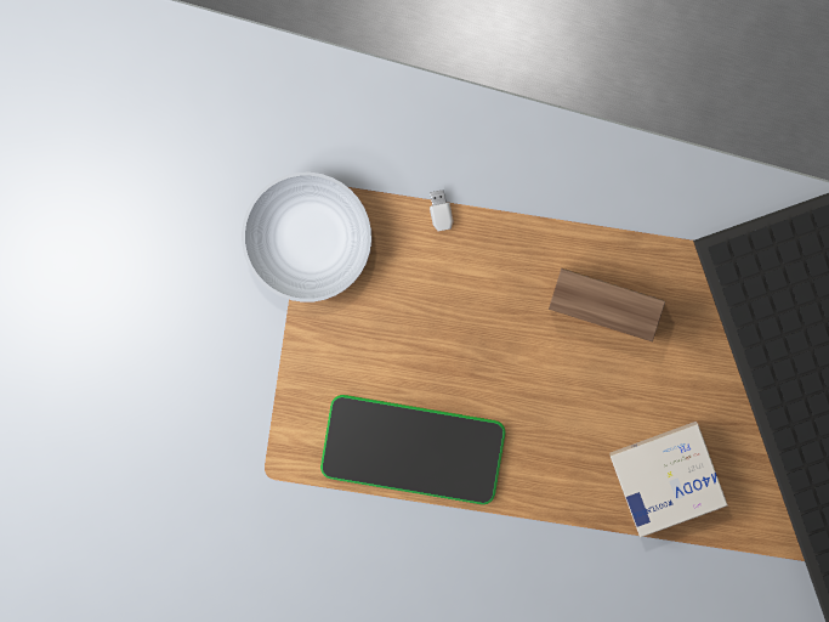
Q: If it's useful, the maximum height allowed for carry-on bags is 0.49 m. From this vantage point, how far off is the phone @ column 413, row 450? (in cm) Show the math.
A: Physical size ≈ 15.4 cm
Endpoints: (325, 434), (499, 464)
Size in the image = √((499 − 325)² + (464 − 434)²) = 177 px
Focal length ≈ 1750 px
Depth = focal length × physical size ÷ size in the image = 1750 × 15.4 ÷ 177 = 152.3 cm
